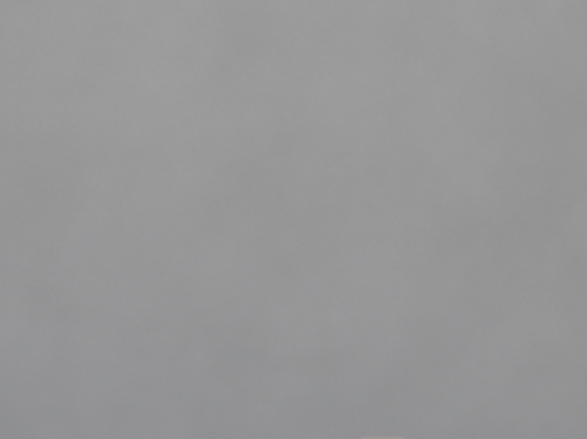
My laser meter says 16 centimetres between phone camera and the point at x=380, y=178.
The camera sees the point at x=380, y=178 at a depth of 16 centimetres.
